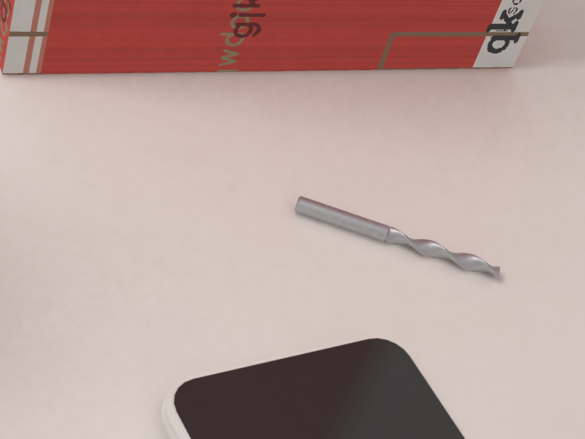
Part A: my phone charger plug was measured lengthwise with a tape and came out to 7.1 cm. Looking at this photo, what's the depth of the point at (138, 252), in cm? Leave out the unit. 41.2
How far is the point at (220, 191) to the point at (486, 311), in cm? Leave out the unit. 9
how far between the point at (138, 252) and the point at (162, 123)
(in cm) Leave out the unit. 6
